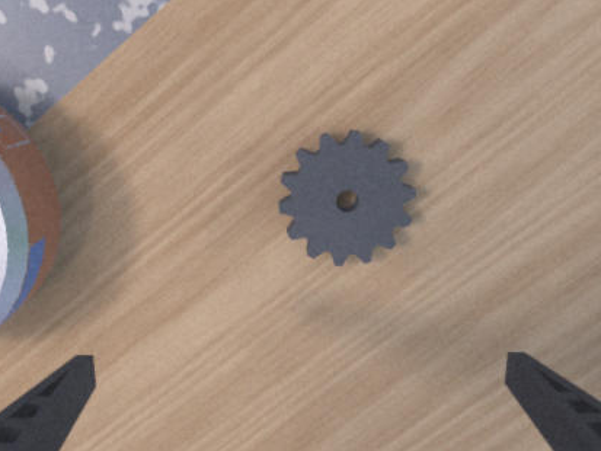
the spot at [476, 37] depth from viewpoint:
18 cm.
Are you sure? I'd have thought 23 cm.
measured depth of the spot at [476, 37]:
18 cm.
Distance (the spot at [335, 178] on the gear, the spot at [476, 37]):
6 cm.
